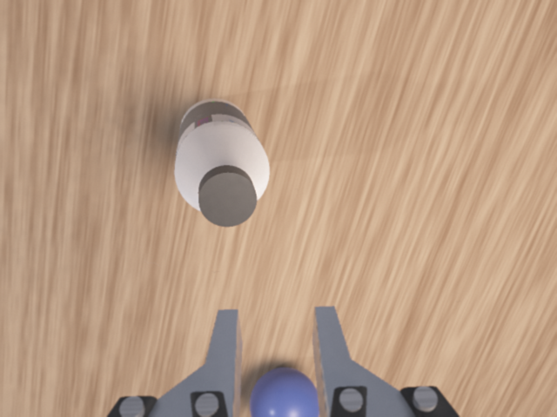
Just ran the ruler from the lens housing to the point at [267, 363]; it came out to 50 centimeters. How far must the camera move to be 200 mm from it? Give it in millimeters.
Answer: 300 mm
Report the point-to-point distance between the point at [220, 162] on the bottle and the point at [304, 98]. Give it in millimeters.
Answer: 164 mm
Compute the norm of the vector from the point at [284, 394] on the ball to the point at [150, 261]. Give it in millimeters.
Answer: 188 mm
